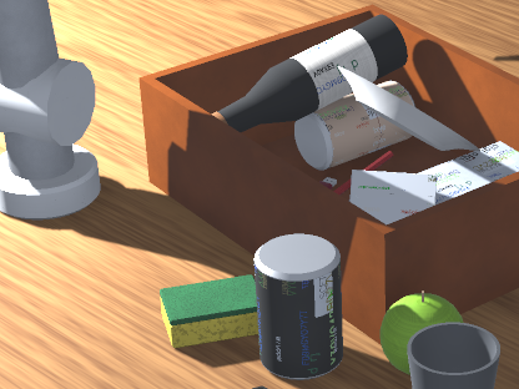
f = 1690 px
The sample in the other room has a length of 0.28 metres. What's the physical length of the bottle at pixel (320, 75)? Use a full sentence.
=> The overall length of the bottle at pixel (320, 75) works out to 0.21 metres.
